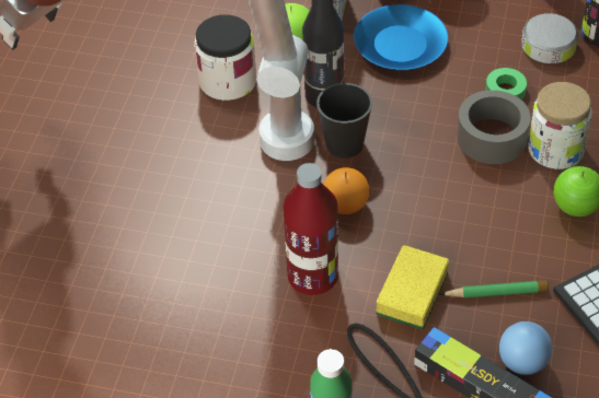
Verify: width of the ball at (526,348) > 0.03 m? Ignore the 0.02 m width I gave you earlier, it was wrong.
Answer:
yep
